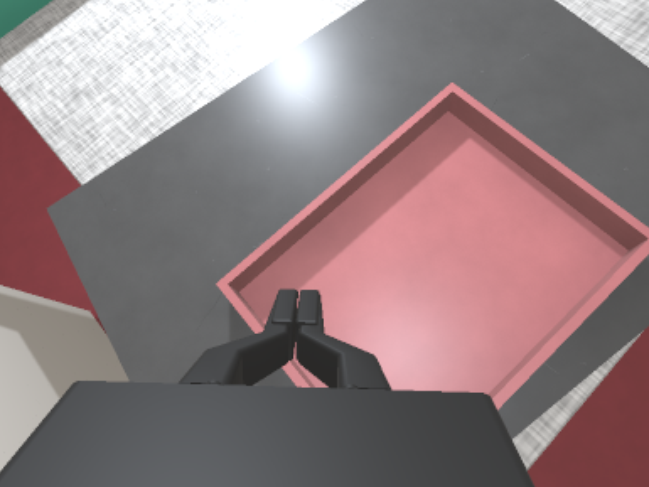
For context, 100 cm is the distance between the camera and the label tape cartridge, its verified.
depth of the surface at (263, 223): 45.1 cm
